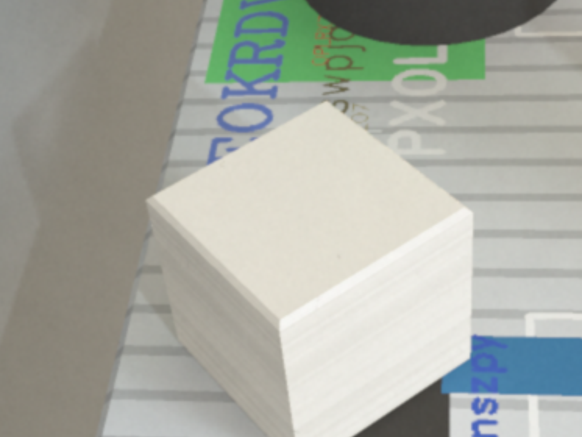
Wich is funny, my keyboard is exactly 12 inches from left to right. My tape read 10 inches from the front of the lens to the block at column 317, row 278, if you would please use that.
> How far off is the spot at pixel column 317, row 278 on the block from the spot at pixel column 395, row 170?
1.4 inches
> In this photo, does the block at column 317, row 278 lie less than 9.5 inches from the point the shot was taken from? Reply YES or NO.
NO
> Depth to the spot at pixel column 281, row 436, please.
10.9 inches
